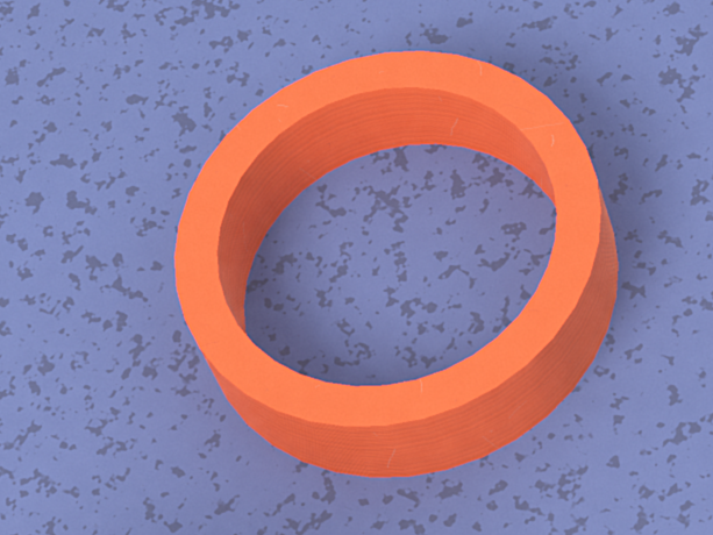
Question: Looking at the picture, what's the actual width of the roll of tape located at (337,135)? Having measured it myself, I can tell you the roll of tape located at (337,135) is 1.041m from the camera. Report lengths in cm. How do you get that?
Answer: Depth = 104.1 cm (given)
Edges: (207, 360), (592, 167)
Size in the image = sqrt((592 - 207)**2 + (360 - 167)**2) = 431 px
Focal length ~ 3540 px
Real size = depth * size in the image / focal length = 104.1 * 431 / 3540 = 12.7 cm
